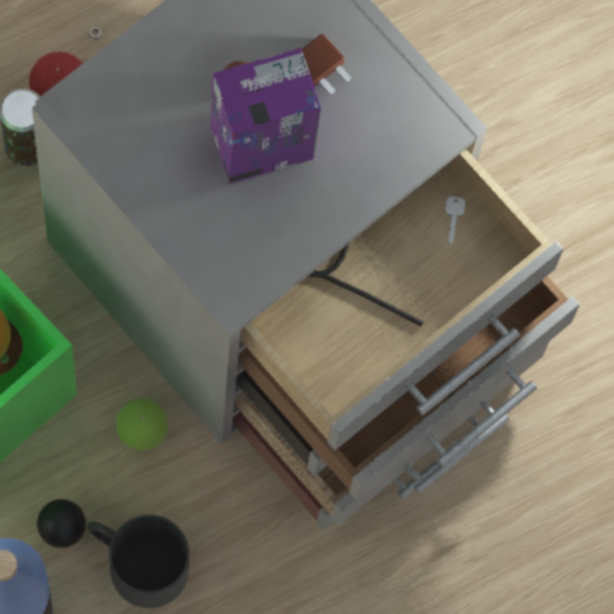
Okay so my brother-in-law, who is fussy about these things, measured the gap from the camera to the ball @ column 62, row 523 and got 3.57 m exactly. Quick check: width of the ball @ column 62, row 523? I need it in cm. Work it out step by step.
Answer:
Distance = 357.0 cm (from the question)
Edge pixels: (37, 523), (85, 523)
Size in the image = 85 - 37 = 48 px
Focal length ≈ 3150 px
True size = distance · size in the image / focal length = 357.0 · 48 / 3150 = 5.4 cm
